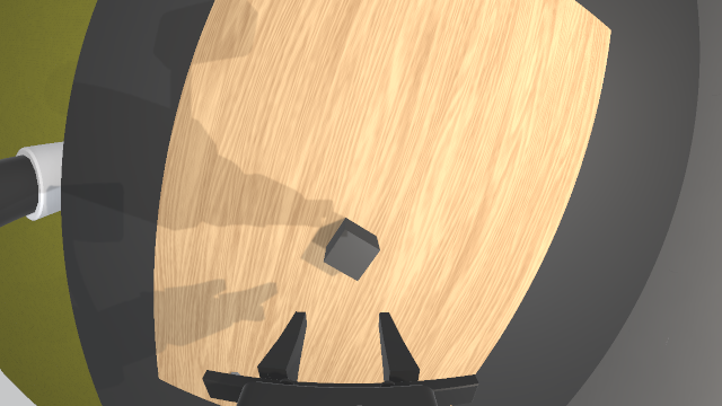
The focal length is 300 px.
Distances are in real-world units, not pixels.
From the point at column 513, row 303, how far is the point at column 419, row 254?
12.3 cm.
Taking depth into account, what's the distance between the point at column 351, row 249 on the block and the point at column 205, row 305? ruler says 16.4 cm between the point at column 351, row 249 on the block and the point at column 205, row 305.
16.4 cm.
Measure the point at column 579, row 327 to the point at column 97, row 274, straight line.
58.3 cm.
